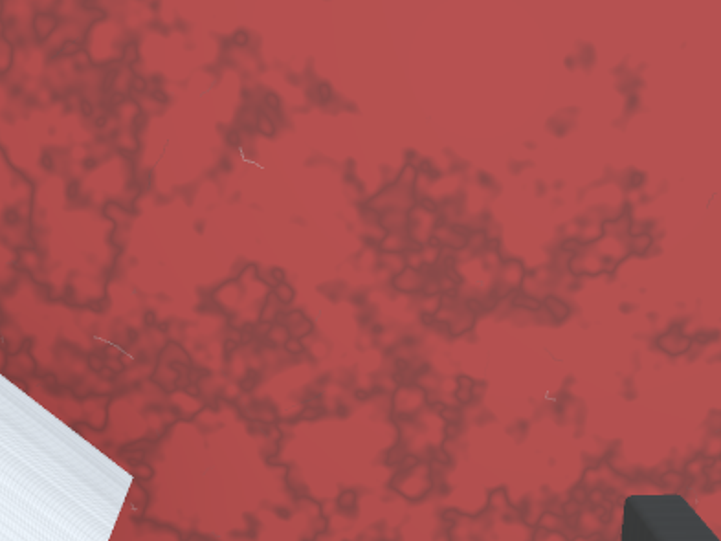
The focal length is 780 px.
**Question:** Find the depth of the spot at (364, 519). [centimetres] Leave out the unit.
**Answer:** 20.7

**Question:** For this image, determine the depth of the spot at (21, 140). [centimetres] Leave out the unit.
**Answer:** 17.5

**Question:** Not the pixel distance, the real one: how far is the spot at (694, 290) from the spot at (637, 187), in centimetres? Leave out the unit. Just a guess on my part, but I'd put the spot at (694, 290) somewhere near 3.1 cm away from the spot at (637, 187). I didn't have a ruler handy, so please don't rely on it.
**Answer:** 3

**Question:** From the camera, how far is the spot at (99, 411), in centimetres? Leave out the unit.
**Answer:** 19.3

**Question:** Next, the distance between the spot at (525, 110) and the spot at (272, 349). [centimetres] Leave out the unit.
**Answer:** 8.3

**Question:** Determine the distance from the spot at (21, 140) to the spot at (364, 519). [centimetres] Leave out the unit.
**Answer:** 12.9

